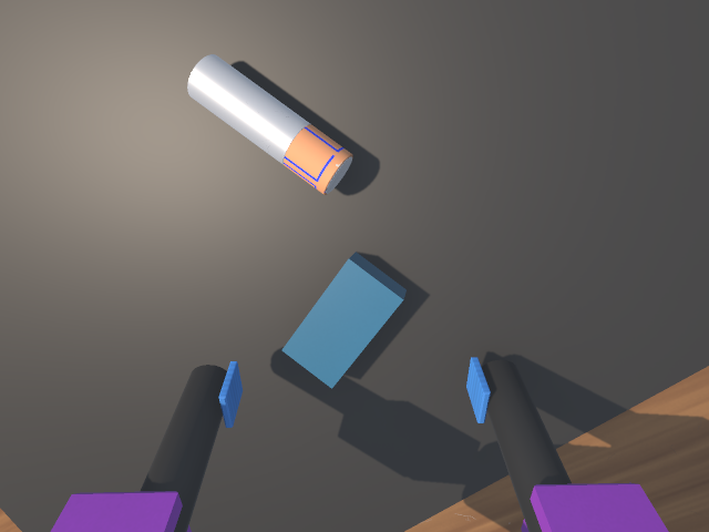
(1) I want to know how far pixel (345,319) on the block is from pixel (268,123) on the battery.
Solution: Approx. 61 mm.
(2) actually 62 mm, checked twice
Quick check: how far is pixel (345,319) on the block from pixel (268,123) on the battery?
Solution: 62 mm.
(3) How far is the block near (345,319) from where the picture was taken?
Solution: Approx. 138 mm.
